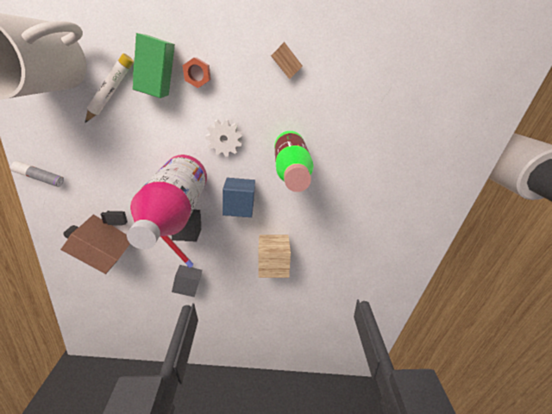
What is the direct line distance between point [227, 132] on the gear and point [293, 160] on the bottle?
About 137 mm.

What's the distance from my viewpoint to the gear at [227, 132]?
About 408 mm.

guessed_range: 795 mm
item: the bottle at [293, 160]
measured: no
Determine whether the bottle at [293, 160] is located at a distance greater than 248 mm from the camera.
Yes.

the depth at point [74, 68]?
About 351 mm.

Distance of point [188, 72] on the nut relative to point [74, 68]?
About 141 mm.

